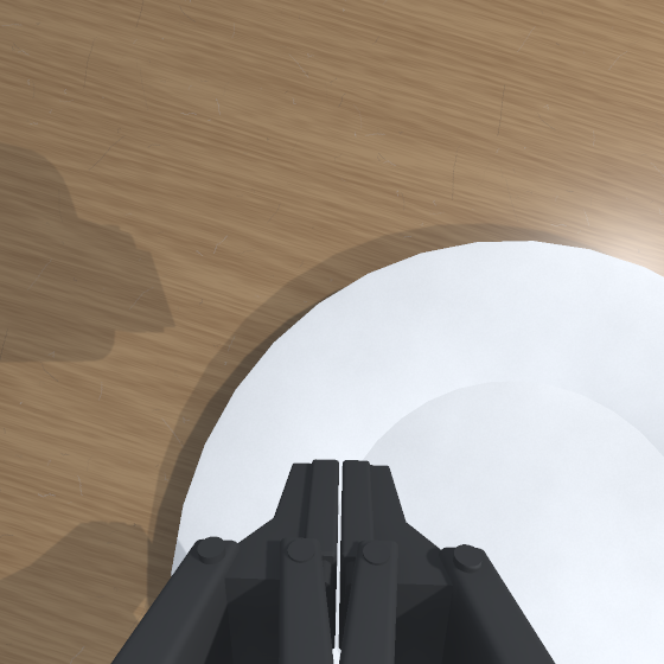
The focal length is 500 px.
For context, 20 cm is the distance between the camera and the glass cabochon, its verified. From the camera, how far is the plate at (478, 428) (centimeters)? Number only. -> 20
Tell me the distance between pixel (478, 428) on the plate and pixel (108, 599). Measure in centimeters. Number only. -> 15.7
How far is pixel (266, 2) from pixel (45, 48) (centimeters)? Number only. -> 9.9
